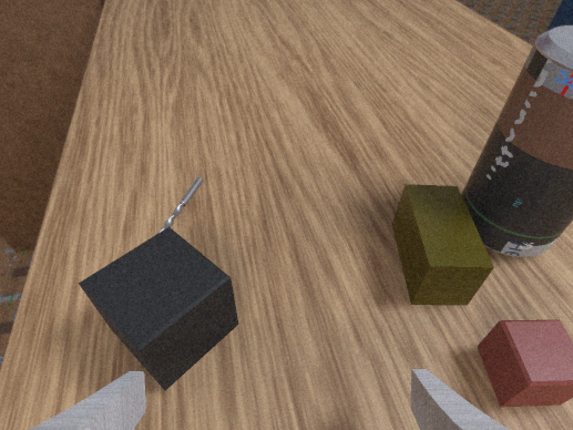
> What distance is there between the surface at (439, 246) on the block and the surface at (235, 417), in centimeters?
13 centimetres.
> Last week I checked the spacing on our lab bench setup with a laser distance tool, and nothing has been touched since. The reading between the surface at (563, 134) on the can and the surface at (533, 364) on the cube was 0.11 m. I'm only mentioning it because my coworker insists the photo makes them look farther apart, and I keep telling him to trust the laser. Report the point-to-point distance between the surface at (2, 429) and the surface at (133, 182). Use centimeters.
16.5 centimetres.
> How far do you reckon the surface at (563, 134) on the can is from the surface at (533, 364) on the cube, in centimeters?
11 centimetres.
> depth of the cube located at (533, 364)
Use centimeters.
15.2 centimetres.
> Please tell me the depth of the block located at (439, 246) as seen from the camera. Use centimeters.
19 centimetres.
